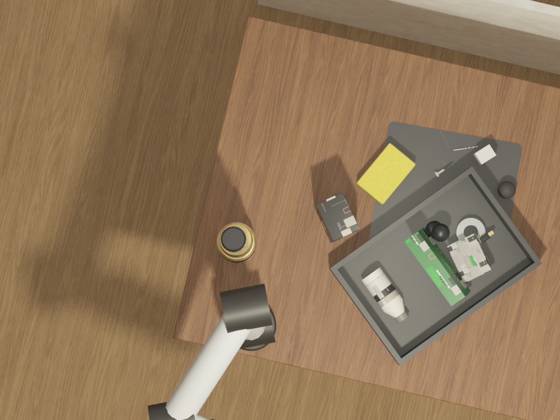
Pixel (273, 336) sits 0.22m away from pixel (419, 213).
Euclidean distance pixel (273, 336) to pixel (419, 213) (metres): 0.22
